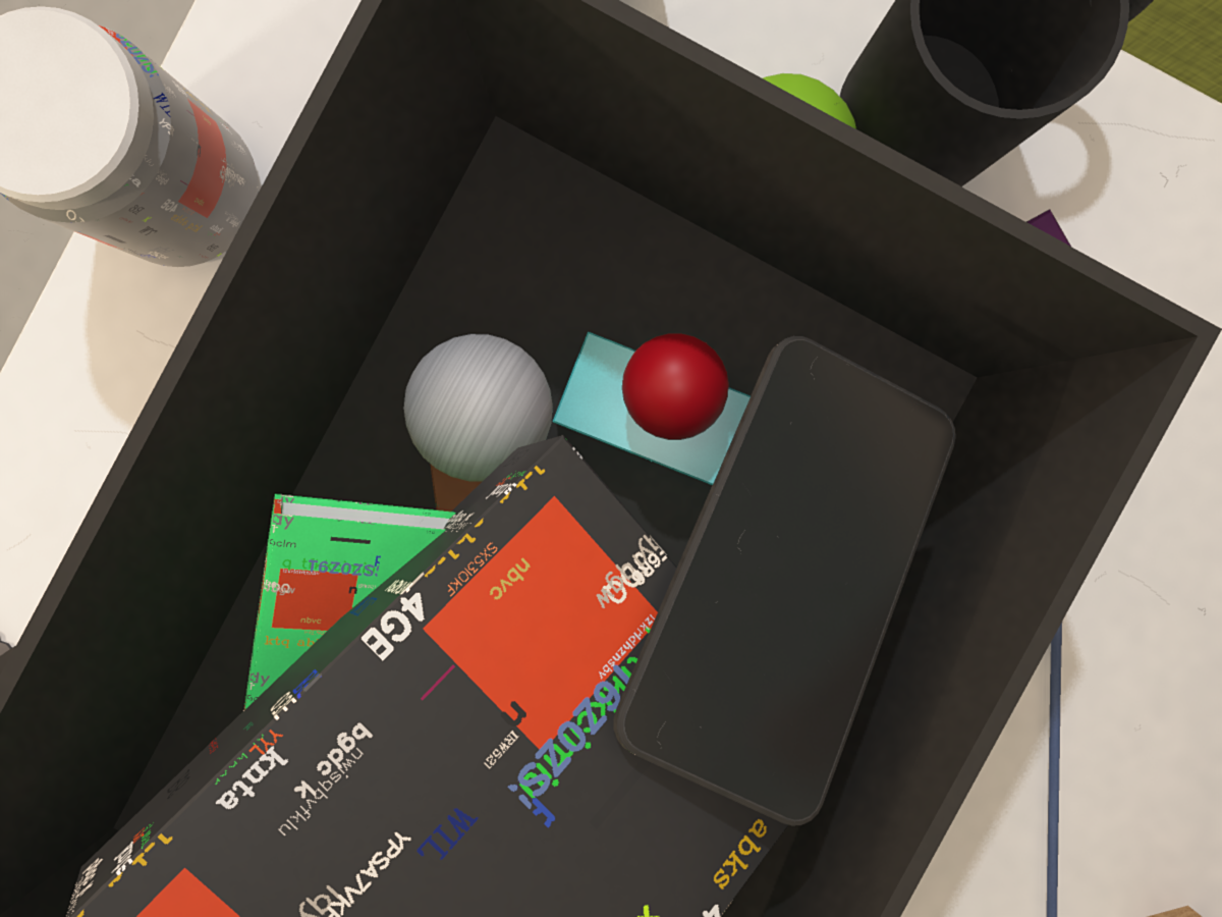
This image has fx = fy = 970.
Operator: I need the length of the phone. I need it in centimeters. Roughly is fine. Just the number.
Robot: 14
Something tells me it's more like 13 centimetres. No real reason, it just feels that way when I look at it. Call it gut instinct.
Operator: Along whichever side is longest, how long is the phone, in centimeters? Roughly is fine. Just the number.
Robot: 14
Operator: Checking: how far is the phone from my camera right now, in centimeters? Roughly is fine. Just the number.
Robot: 31
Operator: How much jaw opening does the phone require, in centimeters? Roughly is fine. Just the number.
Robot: 7
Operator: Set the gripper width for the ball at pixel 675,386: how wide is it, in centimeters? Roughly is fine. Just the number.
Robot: 4
